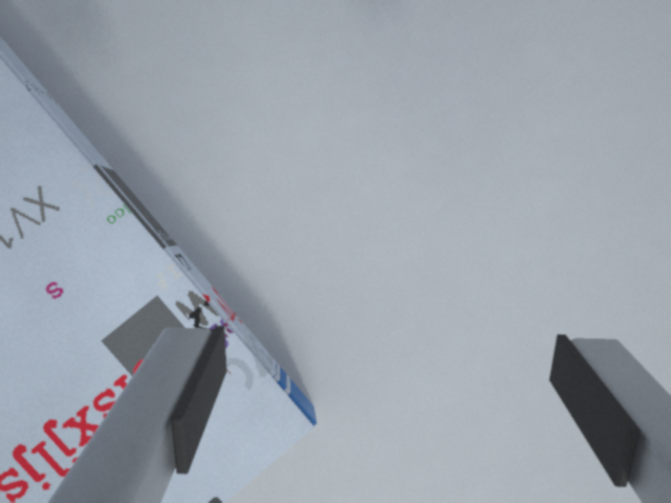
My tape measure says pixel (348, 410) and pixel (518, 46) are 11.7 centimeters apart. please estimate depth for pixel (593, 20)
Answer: about 16.2 centimeters
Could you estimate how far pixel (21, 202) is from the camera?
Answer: about 13.4 centimeters
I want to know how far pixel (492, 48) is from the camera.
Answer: about 15.9 centimeters
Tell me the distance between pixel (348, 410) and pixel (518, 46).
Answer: 11.7 centimeters
